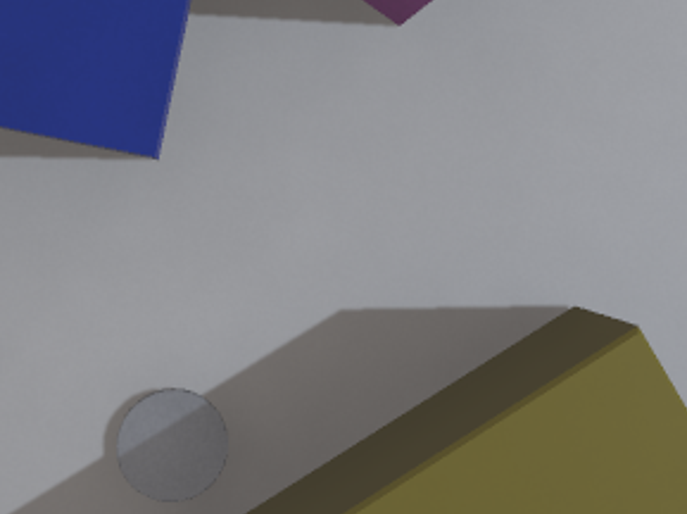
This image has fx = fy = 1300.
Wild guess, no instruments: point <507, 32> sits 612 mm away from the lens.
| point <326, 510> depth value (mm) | 206 |
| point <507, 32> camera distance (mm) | 234 |
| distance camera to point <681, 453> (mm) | 205 |
